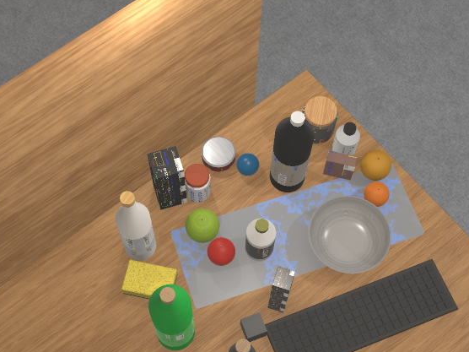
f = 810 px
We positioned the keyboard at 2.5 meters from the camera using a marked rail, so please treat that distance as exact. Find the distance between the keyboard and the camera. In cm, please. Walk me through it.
Depth ≈ 250.0 cm, as given
So the depth is 250.0 cm.
